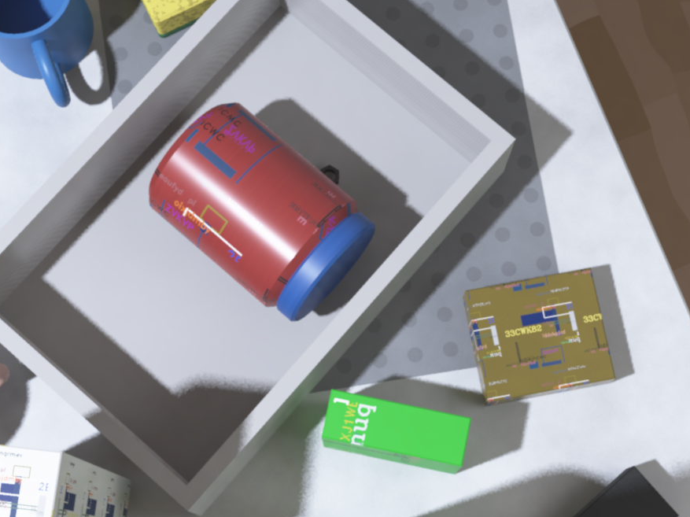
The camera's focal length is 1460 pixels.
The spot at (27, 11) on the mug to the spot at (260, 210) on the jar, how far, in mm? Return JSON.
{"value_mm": 246}
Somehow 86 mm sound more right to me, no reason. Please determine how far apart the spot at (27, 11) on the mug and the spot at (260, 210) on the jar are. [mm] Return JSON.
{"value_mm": 246}
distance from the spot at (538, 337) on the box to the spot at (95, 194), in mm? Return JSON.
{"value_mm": 301}
